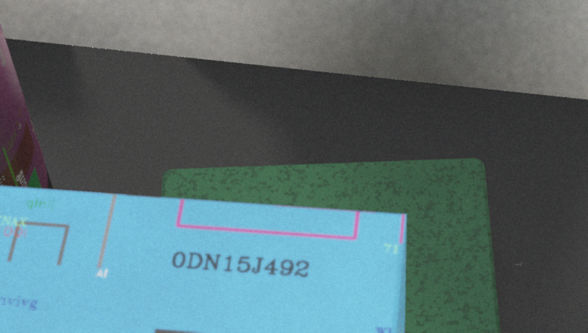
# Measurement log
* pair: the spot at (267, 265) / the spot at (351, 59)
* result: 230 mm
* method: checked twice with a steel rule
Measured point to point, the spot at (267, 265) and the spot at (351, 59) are 230 mm apart.
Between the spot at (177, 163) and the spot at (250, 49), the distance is 47 mm.
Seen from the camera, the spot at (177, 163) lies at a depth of 490 mm.
